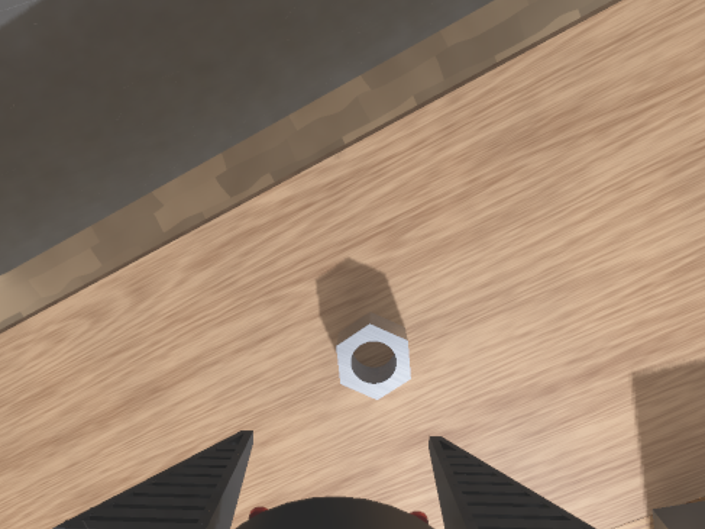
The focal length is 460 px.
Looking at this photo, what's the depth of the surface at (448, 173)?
Roughly 20.4 cm from the viewpoint.

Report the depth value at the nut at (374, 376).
Roughly 21.7 cm.

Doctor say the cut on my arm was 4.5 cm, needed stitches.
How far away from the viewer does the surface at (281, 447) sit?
The surface at (281, 447) sits about 23.8 cm away.

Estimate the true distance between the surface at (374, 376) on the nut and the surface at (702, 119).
Roughly 17.9 cm in a straight line.

